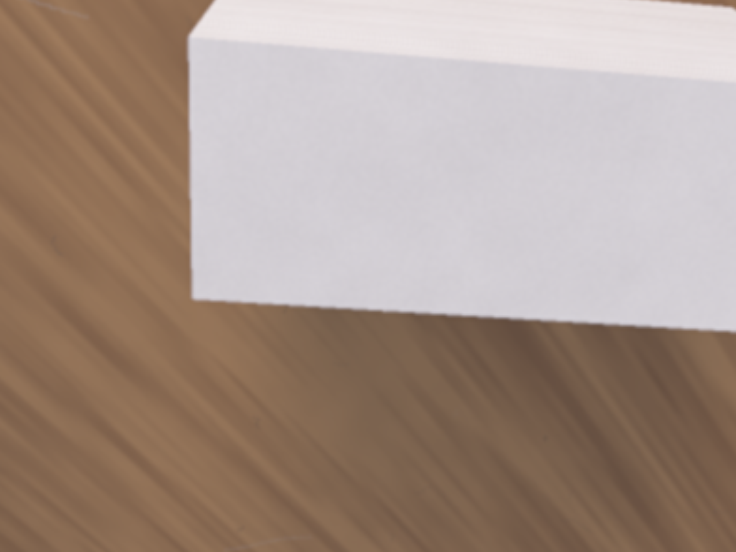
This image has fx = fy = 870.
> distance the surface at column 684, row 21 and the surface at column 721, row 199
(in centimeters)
4.8
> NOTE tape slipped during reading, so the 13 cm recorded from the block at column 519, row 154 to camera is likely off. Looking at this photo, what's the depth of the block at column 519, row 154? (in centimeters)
12.8
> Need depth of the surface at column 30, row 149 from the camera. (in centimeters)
19.5
